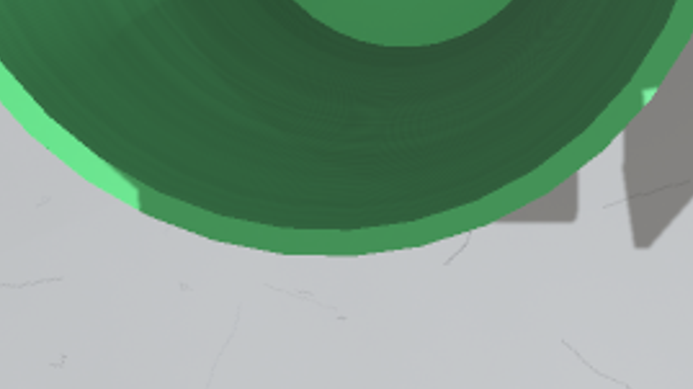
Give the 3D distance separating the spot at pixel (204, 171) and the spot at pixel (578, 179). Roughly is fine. 9 cm
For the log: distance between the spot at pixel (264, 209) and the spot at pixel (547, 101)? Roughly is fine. 4 cm
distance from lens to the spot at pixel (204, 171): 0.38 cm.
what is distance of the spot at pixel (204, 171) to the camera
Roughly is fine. It looks closer to 13 cm, so I'd double-check that 0.38 cm.
